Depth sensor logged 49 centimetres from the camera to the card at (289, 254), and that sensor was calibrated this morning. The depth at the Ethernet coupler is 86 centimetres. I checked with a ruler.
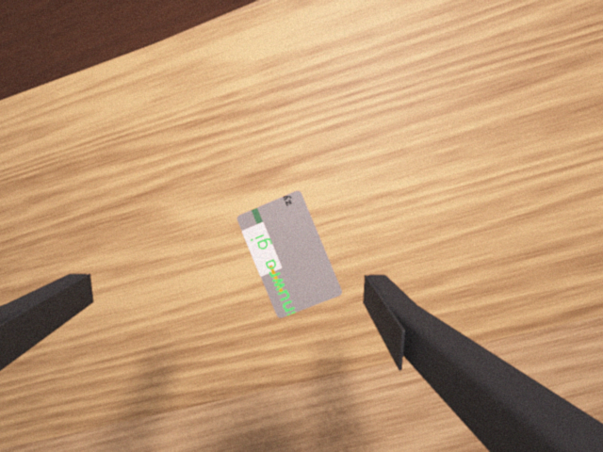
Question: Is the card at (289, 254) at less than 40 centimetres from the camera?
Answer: Nope

